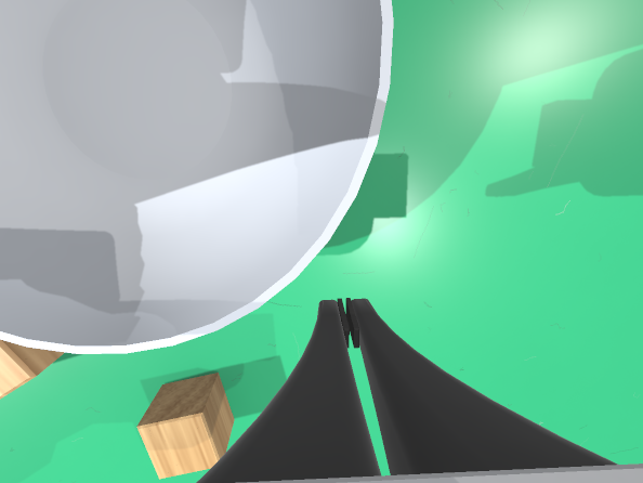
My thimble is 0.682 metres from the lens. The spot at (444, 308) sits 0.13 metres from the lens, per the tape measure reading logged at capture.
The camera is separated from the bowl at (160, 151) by 0.108 metres.
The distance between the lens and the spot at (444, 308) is 0.13 metres.
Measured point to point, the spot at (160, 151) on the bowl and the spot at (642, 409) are 0.214 metres apart.
